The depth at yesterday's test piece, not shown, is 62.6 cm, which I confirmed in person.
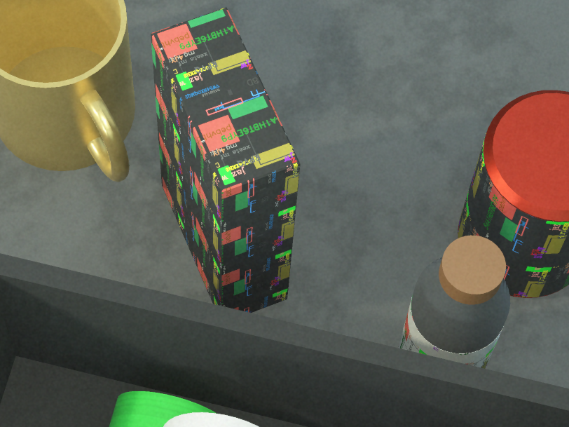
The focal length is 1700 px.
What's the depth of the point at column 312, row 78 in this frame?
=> About 99.4 cm from the camera.
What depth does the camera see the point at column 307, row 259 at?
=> About 94.5 cm from the camera.
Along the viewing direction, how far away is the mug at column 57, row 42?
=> Its depth is about 98.7 cm.
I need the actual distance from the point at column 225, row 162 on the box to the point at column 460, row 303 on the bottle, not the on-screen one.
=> That's roughly 13.1 cm.
